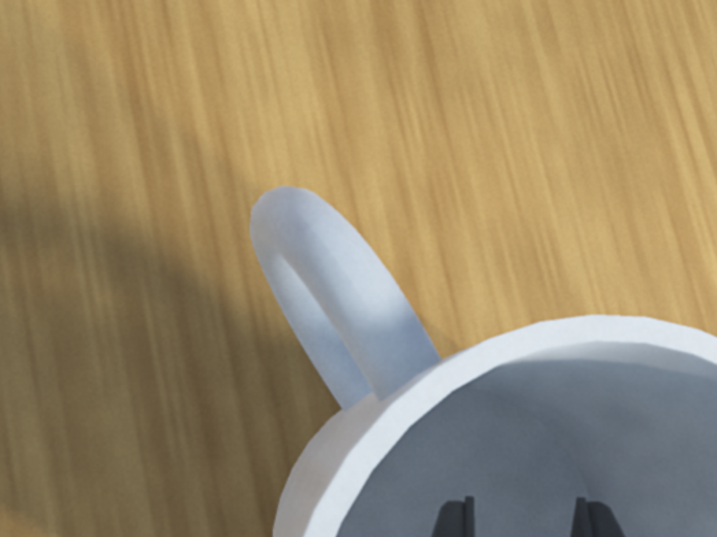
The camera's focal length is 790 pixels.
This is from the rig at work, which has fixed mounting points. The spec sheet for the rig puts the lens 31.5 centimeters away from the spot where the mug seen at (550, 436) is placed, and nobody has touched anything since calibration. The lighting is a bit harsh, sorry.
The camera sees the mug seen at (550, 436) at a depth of 31.5 centimeters.
